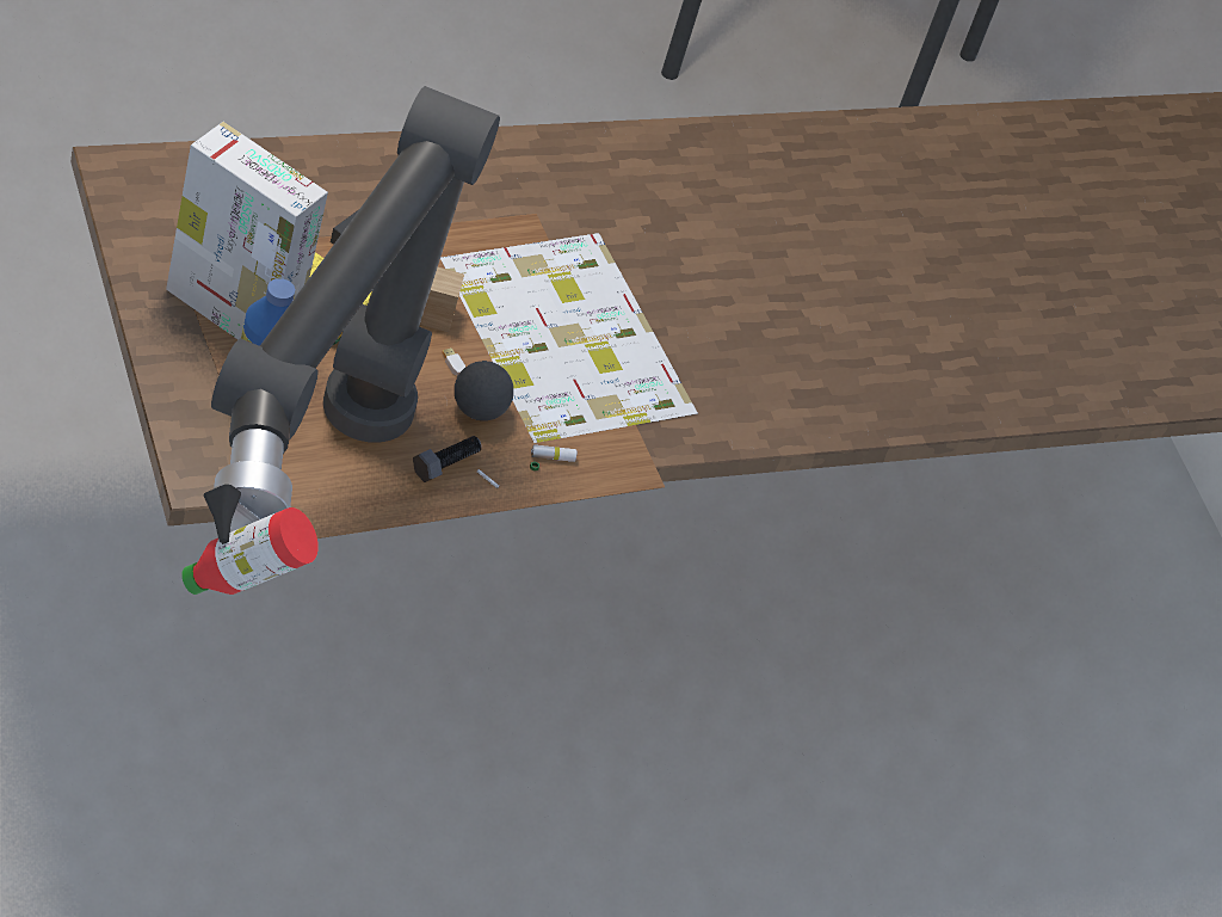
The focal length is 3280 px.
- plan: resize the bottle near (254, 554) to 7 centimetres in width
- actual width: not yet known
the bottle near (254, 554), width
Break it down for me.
Distance from the camera: about 322.6 cm
Opposite edges: (237, 529), (260, 583)
Size in pixels = sqrt((260 - 237)^2 + (583 - 529)^2) = 59 px
Real size = distance from the camera * size in pixels / focal length = 322.6 * 59 / 3280 = 5.8 cm
